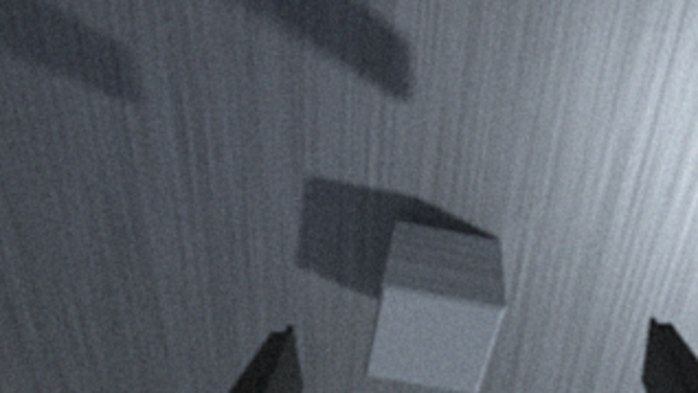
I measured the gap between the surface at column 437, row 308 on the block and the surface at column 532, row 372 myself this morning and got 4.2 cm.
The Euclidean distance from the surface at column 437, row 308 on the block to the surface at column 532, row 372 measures 4.2 cm.
